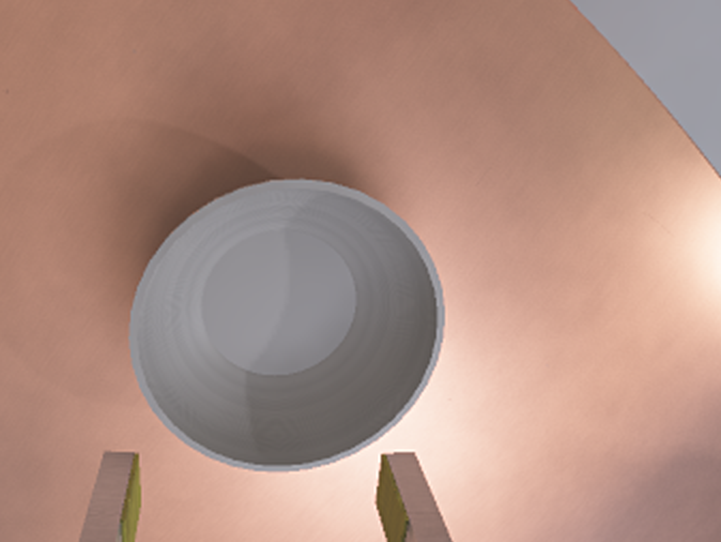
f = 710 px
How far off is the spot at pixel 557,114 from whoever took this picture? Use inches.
11.5 in
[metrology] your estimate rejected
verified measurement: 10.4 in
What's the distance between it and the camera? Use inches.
10.4 in
